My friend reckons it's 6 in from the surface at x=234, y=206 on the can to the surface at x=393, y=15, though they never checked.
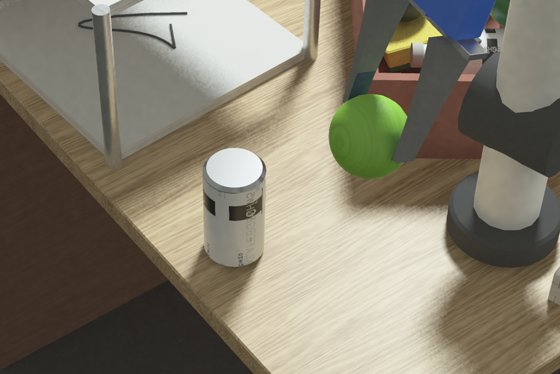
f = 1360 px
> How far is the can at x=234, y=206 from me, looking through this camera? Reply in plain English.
The depth at the can at x=234, y=206 is 55 in.
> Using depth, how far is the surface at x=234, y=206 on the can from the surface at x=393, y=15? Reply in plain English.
Going straight from the surface at x=234, y=206 on the can to the surface at x=393, y=15 covers 15 in.
